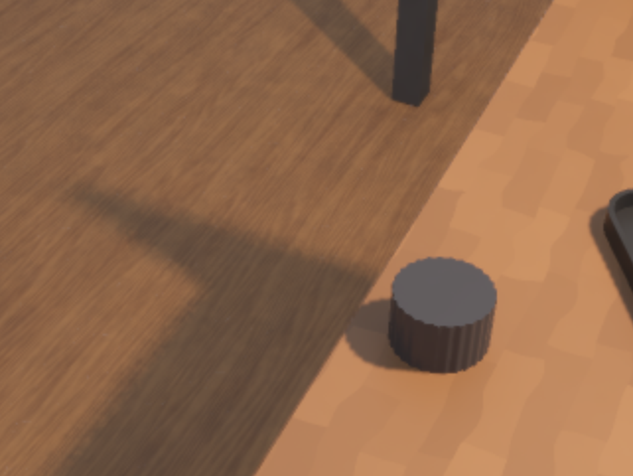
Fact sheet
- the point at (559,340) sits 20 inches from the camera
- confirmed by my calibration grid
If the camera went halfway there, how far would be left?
10 inches
